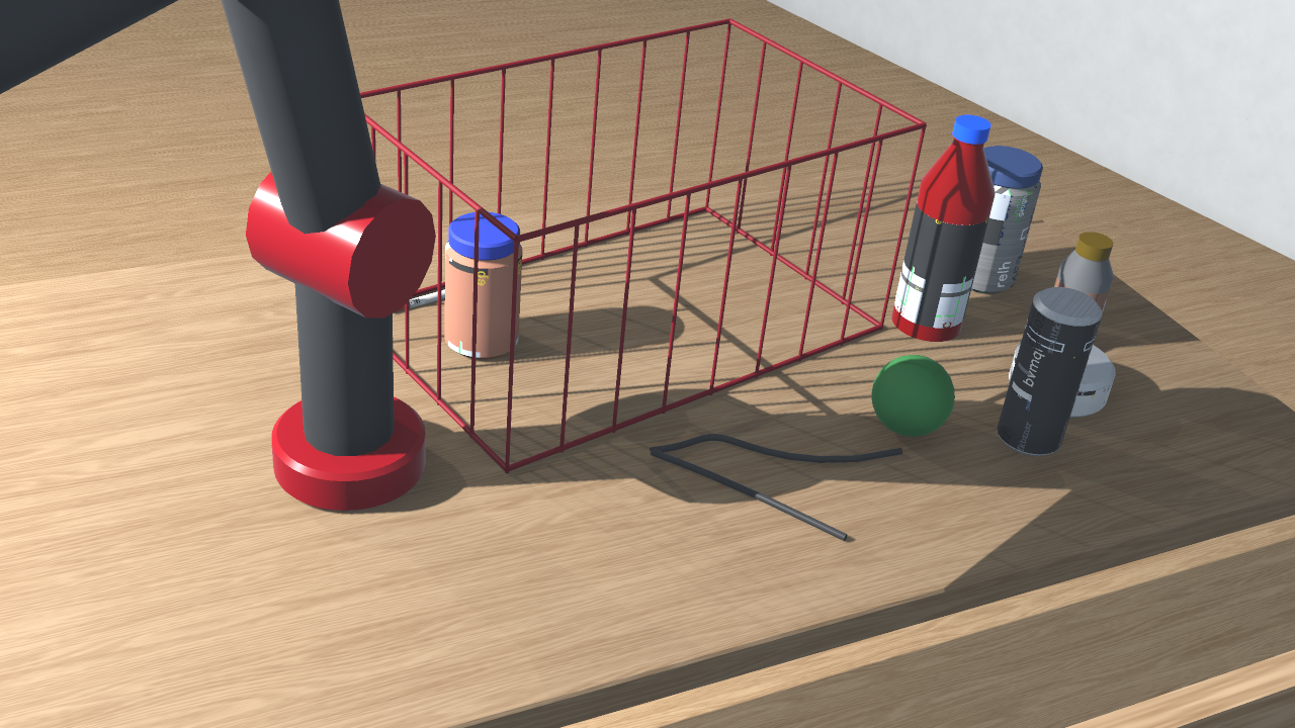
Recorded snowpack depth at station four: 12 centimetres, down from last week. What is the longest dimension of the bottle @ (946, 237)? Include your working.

Depth ~ 125.2 cm
Opposite edges: (920, 339), (975, 116)
Size in pixels = sqrt((975 - 920)**2 + (339 - 116)**2) = 230 px
Focal length ~ 1430 px
Real size = depth * size in pixels / focal length = 125.2 * 230 / 1430 = 20.1 cm
